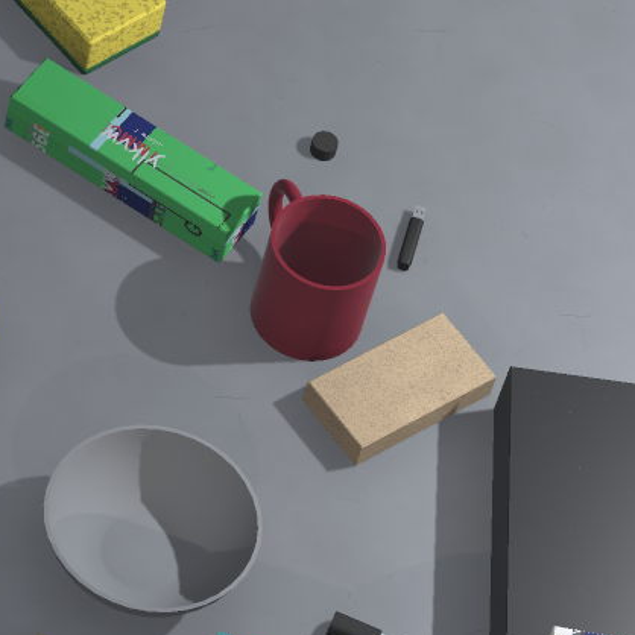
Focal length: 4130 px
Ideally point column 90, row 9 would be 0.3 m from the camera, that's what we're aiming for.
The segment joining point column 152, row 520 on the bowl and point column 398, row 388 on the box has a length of 0.2 m.
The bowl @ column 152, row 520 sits 2.7 m from the camera.
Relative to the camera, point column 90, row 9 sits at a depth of 2.9 m.
